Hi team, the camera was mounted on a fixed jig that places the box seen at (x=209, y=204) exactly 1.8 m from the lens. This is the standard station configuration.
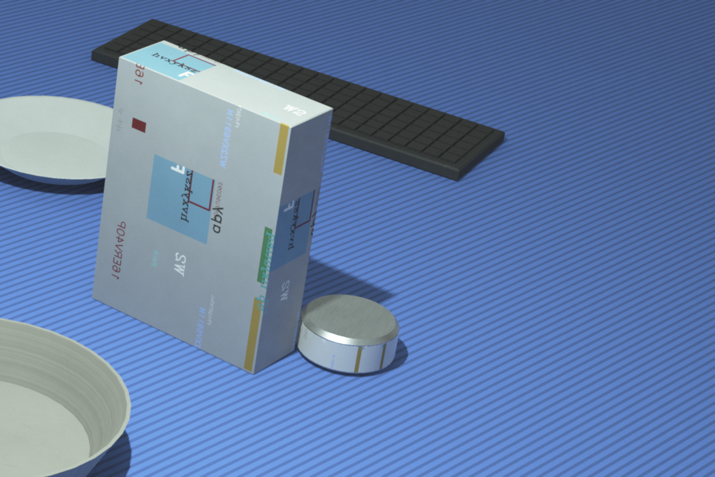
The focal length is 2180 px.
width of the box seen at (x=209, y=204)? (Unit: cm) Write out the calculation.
Distance from the camera = 180.0 cm (from the question)
Edges: (103, 190), (314, 224)
Apparent size = sqrt((314 - 103)**2 + (224 - 190)**2) = 214 px
Physical size = distance from the camera * apparent size / focal length = 180.0 * 214 / 2180 = 17.7 cm
